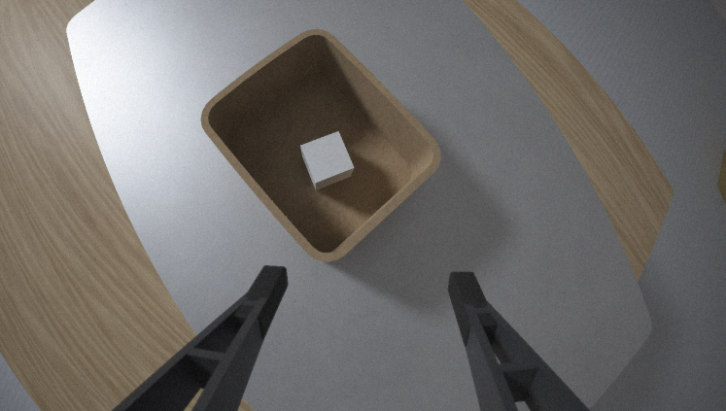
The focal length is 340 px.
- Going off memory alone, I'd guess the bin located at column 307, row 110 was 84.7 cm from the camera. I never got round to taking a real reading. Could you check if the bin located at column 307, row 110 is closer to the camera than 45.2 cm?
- Yes
